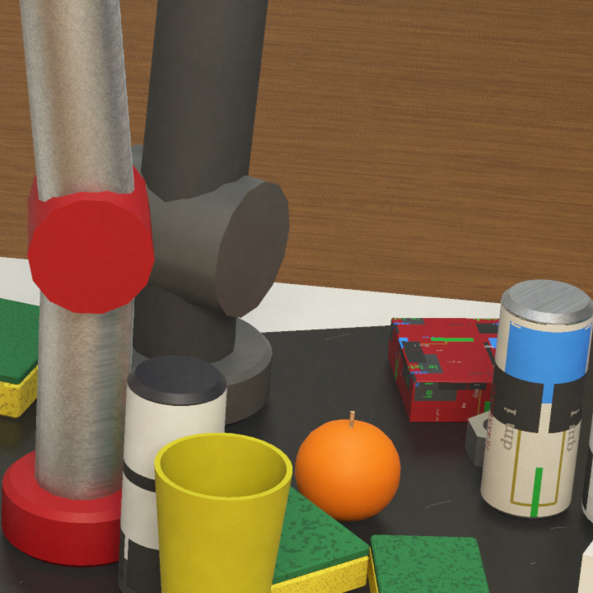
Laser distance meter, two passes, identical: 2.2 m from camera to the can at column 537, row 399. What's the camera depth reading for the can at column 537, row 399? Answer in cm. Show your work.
Distance = 220.0 cm (given)
So the depth is 220.0 cm.
